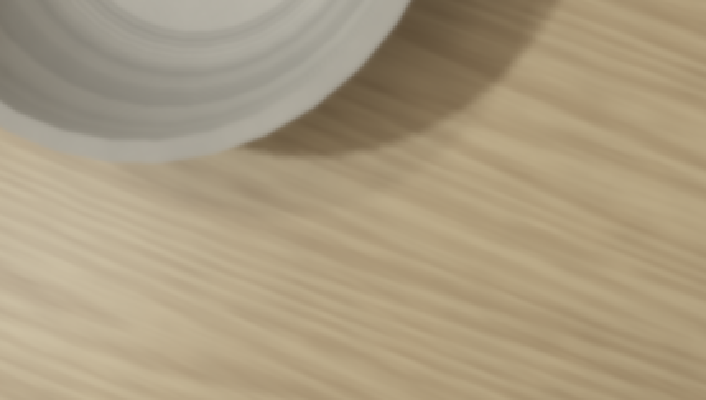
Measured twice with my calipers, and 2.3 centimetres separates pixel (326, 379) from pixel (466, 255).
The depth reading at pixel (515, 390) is 11.3 centimetres.
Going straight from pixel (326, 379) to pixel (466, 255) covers 2.3 centimetres.
